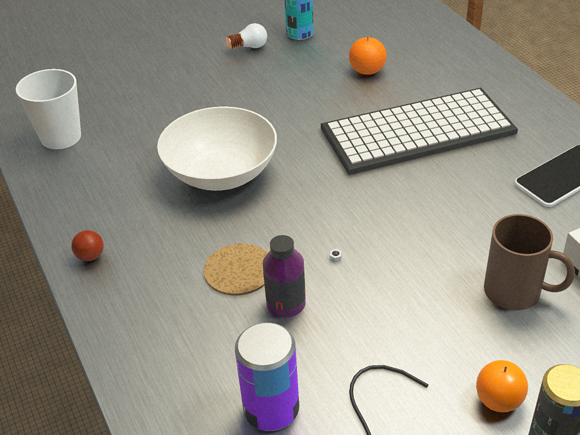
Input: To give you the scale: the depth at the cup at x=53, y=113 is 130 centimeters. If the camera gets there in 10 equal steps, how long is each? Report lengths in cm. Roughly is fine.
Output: 13 centimeters
